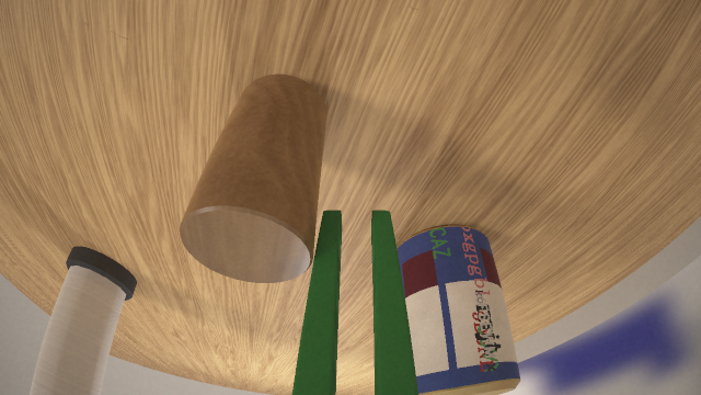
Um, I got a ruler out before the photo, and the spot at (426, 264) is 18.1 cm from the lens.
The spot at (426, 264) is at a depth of 18.1 cm.
